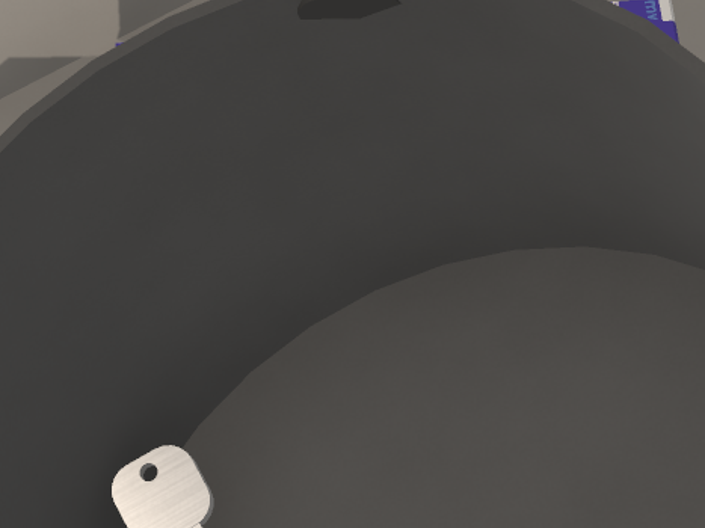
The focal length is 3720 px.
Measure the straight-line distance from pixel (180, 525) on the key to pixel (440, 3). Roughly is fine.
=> Approximately 5 inches.
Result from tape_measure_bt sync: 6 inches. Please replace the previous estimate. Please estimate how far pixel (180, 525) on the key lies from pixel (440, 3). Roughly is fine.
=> 6 inches.
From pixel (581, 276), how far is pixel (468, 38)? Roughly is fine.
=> Approximately 4 inches.
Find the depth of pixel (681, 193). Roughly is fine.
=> Approximately 33 inches.
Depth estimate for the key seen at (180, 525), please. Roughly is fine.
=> Approximately 34 inches.
